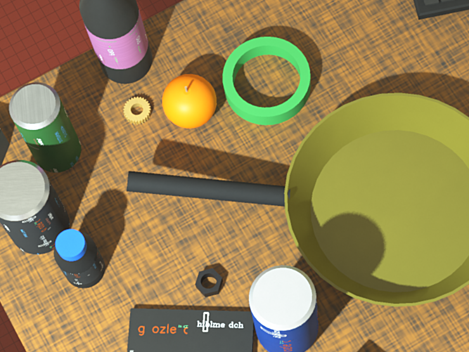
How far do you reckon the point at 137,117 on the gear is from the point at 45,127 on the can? 0.15 m.
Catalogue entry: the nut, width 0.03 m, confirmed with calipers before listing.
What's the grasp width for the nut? 0.03 m.
